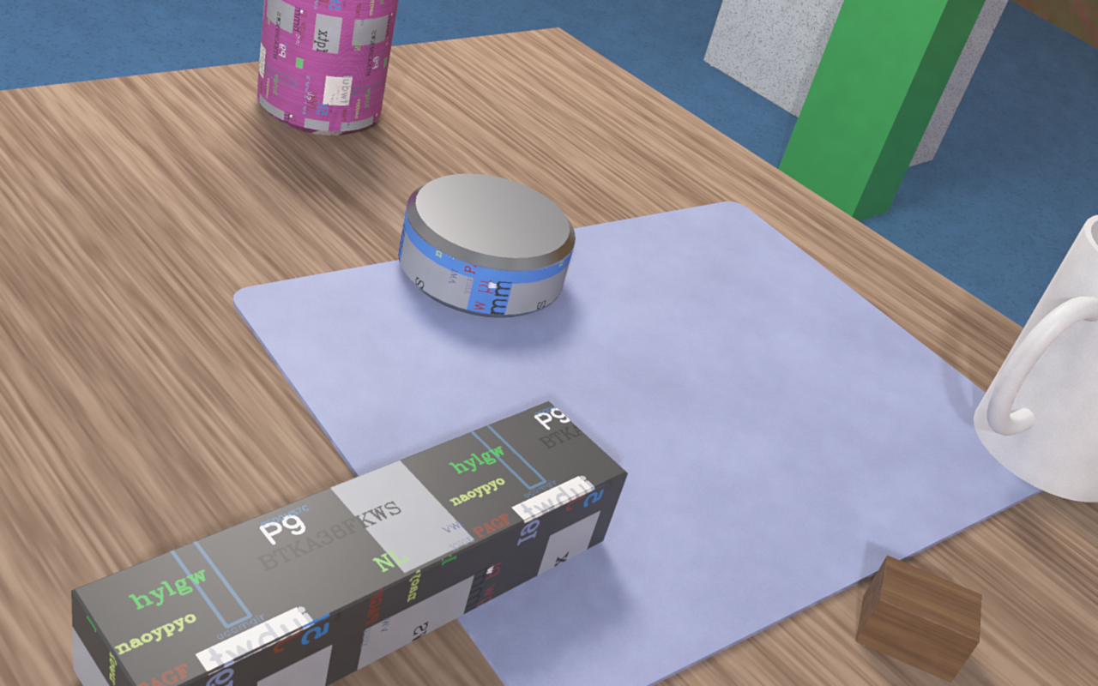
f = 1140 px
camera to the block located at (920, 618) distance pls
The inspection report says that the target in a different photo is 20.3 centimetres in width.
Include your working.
True size ~ 4.5 cm
Opposite edges: (864, 594), (978, 643)
Apparent size = sqrt((978 - 864)**2 + (643 - 594)**2) = 124 px
Depth = focal length * true size / apparent size = 1140 * 4.5 / 124 = 41.4 cm
